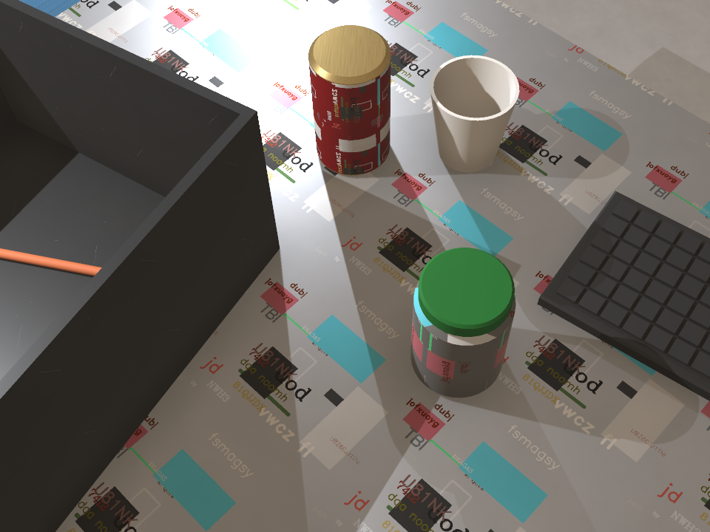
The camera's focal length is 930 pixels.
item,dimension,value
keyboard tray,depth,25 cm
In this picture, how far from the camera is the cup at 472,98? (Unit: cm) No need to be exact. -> 82
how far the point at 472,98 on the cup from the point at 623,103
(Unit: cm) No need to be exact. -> 15
